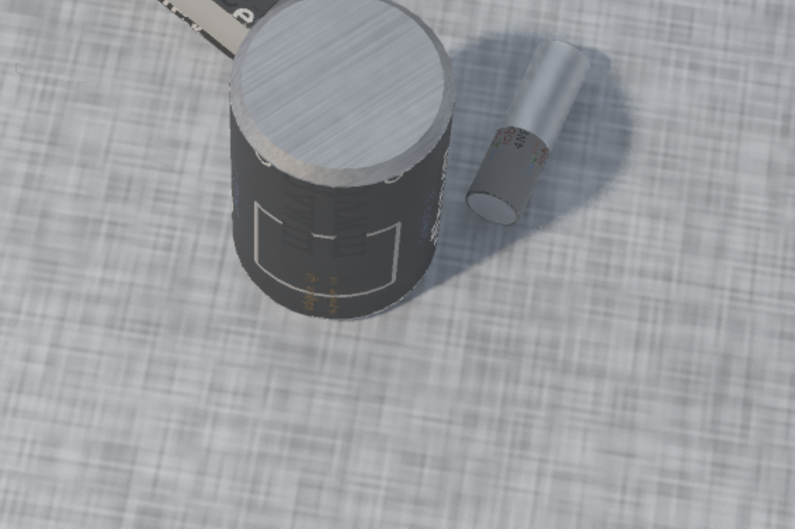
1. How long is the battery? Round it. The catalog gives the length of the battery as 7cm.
7cm
